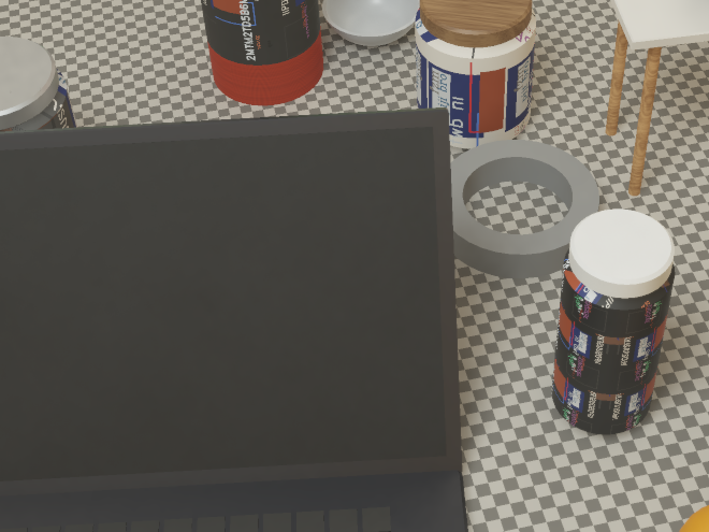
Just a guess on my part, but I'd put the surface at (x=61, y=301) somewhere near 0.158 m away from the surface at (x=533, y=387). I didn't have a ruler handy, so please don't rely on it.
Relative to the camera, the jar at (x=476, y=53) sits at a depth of 0.928 m.
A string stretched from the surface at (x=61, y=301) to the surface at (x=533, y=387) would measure 0.295 m.
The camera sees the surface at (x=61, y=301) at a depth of 0.766 m.
